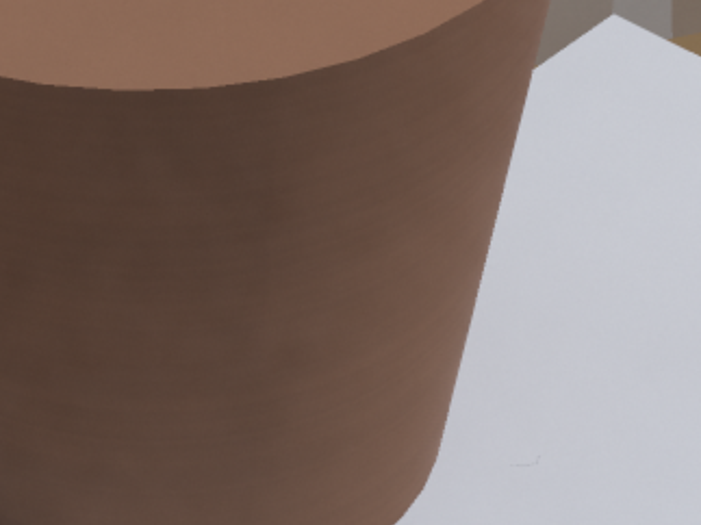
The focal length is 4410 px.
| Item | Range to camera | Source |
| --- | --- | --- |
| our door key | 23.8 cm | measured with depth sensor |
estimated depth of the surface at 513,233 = 67.5 cm
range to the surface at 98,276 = 56 cm
